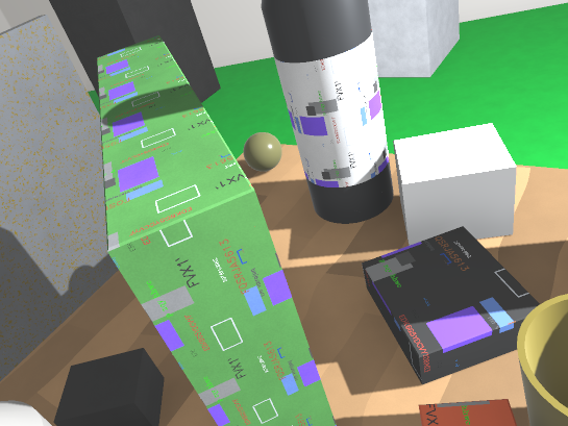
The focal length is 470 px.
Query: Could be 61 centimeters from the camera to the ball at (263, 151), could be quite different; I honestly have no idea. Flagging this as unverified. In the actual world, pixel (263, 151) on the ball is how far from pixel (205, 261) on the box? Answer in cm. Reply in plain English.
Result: About 34 centimeters apart.
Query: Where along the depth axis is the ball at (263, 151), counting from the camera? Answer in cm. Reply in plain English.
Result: Estimated at 50 centimeters.
